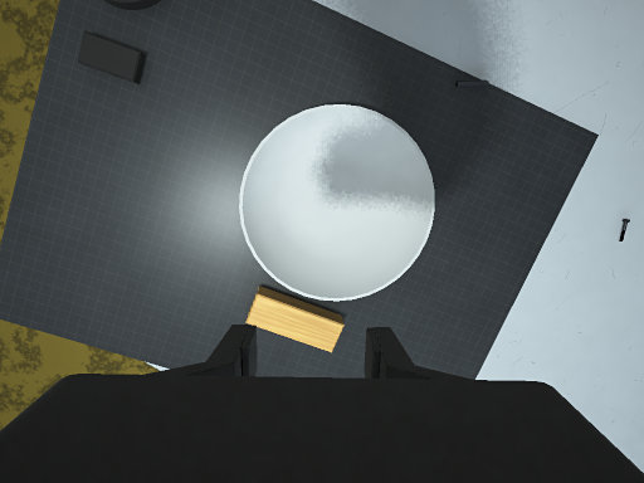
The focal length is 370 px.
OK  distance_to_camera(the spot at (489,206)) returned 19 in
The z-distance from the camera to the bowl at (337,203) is 18 in.
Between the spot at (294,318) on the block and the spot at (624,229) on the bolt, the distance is 18 in.
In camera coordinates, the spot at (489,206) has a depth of 19 in.
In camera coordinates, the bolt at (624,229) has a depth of 20 in.
